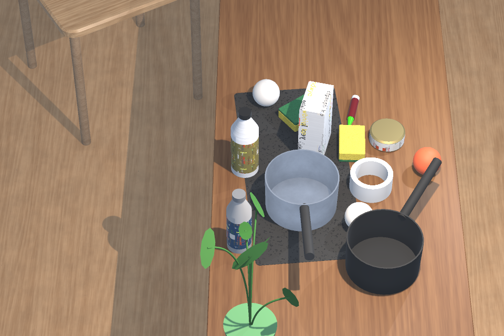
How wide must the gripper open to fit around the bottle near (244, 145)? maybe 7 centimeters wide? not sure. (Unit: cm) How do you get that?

Depth ≈ 349.7 cm
Edges: (231, 142), (258, 142)
Size in the image = 258 − 231 = 27 px
Focal length ≈ 1520 px
Real size = depth × size in the image ÷ focal length = 349.7 × 27 ÷ 1520 = 6.2 cm
